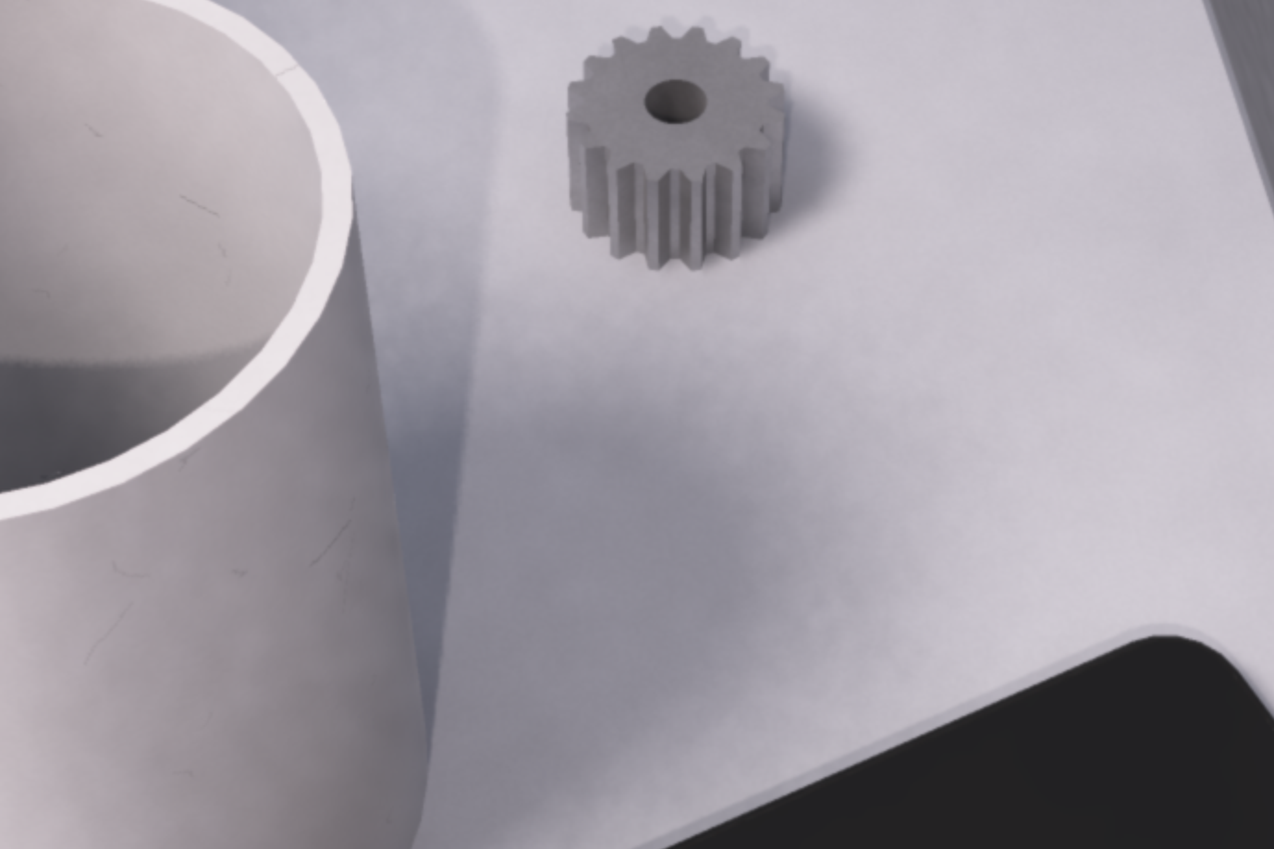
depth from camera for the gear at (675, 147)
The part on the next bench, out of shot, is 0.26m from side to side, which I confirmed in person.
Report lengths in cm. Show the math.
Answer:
True size ≈ 3.3 cm
Edges: (568, 148), (783, 148)
Size in the image = 783 − 568 = 215 px
Focal length ≈ 2690 px
Distance = focal length × true size ÷ size in the image = 2690 × 3.3 ÷ 215 = 41.3 cm
